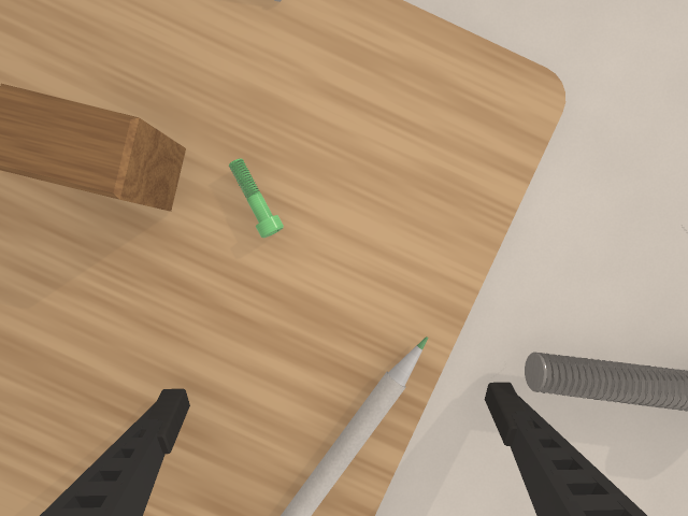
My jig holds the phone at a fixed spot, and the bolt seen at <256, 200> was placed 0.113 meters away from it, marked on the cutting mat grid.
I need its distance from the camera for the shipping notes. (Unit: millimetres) 113 mm
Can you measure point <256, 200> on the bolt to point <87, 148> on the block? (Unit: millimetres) 43 mm
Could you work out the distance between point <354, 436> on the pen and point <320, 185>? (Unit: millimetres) 79 mm
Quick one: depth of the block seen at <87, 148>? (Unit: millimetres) 89 mm
